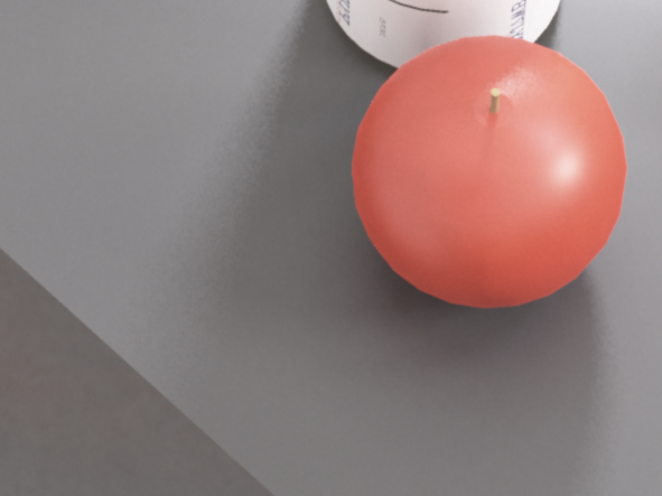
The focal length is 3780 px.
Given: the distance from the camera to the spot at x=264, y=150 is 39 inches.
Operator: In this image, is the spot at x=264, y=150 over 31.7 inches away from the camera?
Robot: Yes
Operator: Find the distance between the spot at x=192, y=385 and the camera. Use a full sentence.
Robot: The z-distance from the camera to the spot at x=192, y=385 is 37.8 inches.
